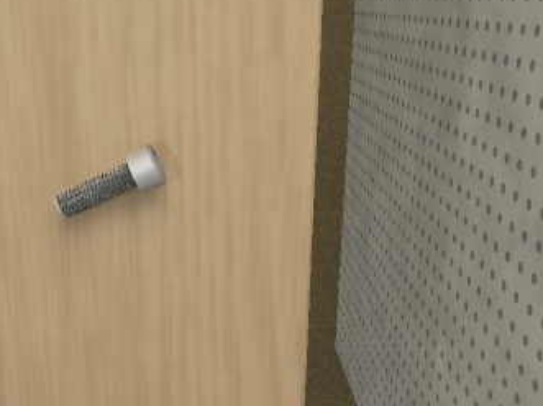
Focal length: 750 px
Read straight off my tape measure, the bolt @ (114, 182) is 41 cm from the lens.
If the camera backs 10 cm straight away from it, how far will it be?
51 cm
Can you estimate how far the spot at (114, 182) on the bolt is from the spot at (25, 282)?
9 cm
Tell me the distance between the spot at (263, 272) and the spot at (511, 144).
30 cm
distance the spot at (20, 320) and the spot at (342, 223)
99 cm
